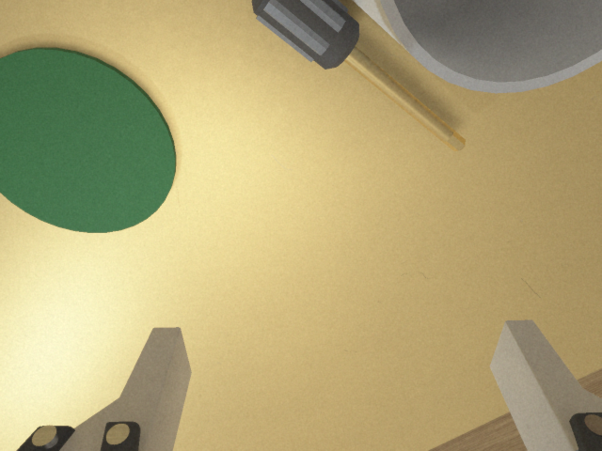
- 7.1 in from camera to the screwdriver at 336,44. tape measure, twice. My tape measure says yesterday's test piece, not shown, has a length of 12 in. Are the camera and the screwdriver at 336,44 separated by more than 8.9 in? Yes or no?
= No.
